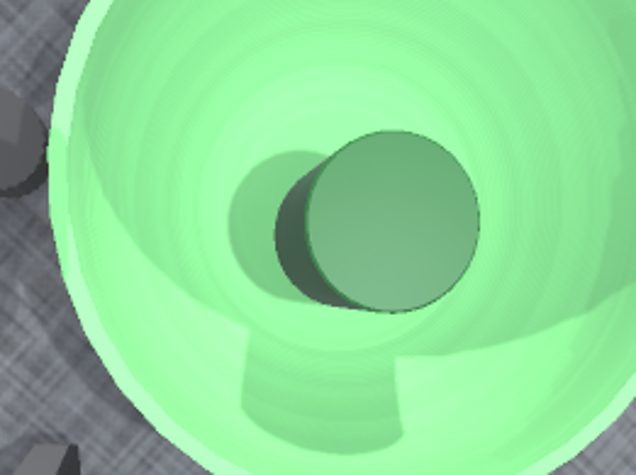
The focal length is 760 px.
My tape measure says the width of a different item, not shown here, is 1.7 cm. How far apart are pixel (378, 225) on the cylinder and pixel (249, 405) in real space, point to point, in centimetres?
4.7

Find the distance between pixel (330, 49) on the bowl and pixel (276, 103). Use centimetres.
1.6

